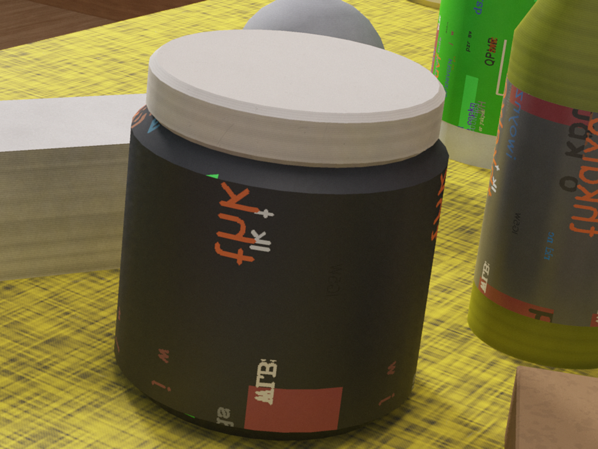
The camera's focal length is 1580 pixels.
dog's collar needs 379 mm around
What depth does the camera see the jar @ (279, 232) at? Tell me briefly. About 407 mm.
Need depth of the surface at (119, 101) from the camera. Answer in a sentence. The depth is 558 mm.
